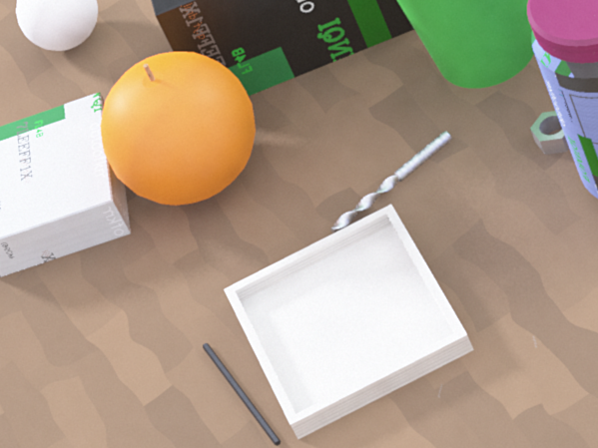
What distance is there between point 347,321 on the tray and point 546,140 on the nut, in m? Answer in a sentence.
My estimate is 0.13 metres.

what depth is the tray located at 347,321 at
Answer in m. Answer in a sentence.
It's roughly 1.32 metres from the lens.

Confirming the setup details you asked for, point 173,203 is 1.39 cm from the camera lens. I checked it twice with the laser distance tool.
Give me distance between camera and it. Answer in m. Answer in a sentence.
It looks closer to 1.39 metres, so I'd double-check that 1.39 cm.

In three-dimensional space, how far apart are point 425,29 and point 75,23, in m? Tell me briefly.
Estimated: 0.22 metres.

